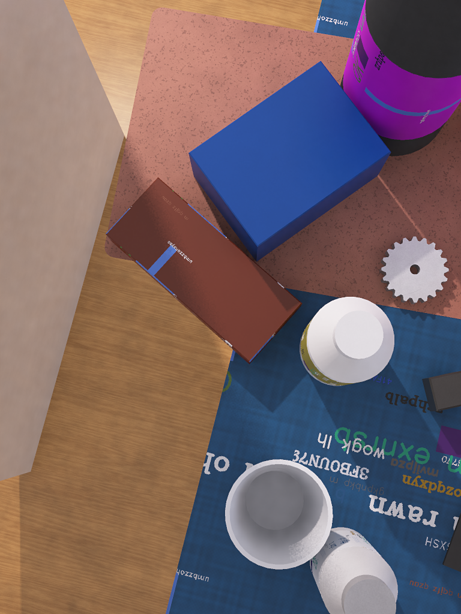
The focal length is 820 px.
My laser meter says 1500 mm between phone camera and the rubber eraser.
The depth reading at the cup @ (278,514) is 612 mm.
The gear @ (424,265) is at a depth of 626 mm.
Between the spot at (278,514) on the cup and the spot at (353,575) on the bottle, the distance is 127 mm.
